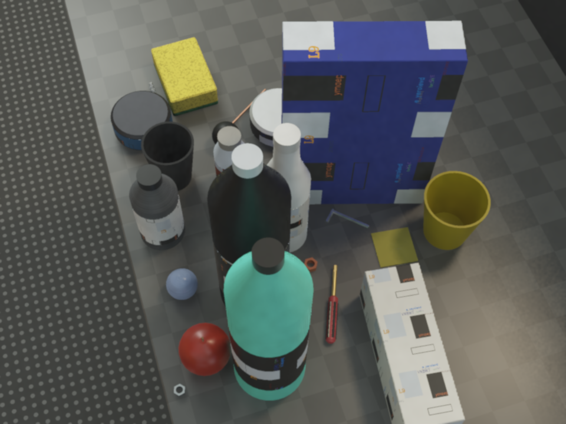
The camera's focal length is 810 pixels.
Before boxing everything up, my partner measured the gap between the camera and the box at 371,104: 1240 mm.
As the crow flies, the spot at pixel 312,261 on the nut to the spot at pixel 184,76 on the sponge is 456 mm.
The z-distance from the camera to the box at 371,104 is 1240 mm.
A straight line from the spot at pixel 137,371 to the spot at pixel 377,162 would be 1264 mm long.
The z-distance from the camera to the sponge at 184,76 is 1589 mm.
